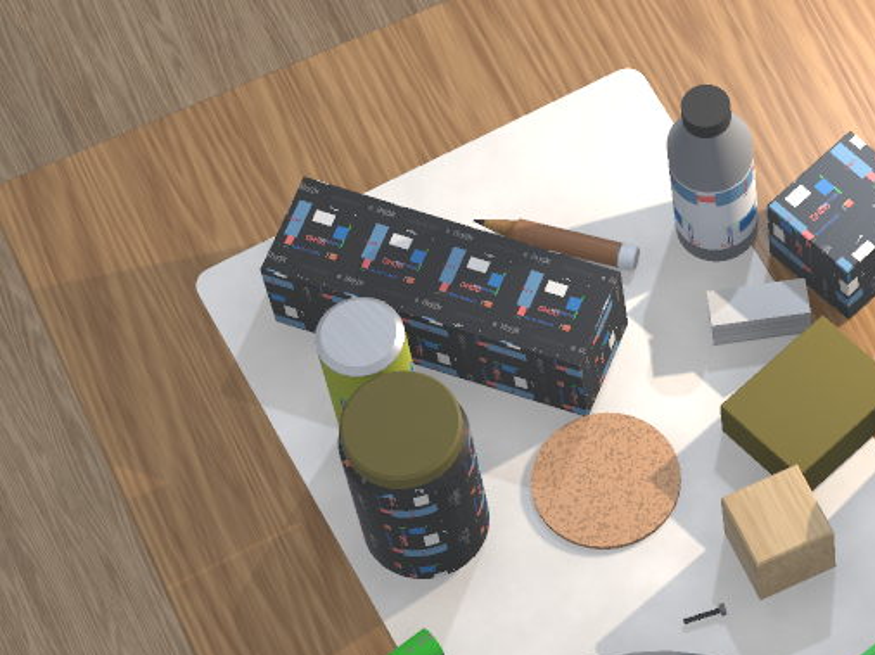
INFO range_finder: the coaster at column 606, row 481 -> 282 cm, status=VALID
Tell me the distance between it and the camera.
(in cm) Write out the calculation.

Distance ≈ 282.0 cm (from the question)
Answer: 282.0 cm
